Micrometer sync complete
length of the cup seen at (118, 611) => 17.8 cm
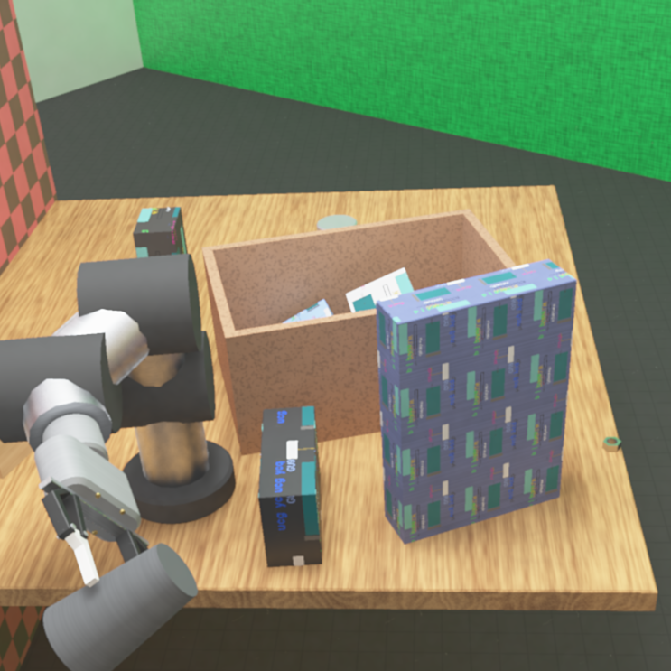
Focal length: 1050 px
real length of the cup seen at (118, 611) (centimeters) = 17.8
